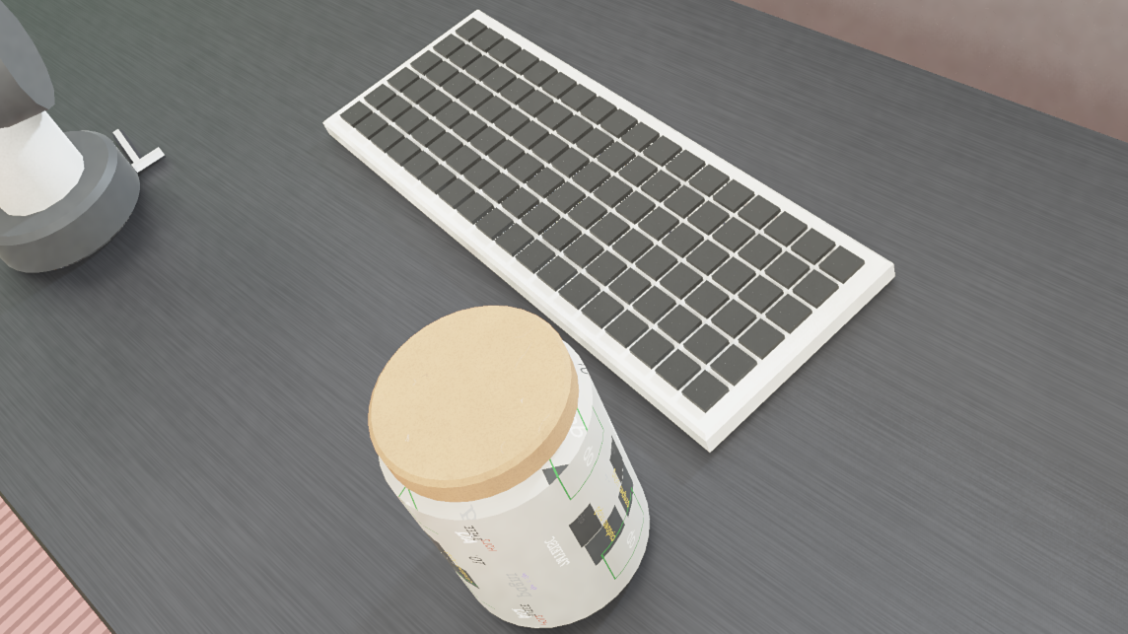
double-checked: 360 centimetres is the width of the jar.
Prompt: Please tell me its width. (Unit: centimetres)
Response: About 8.4 centimetres, going by the photo. Is 360 centimetres a typo?

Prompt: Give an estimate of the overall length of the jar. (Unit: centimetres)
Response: Around 14.3 centimetres long.

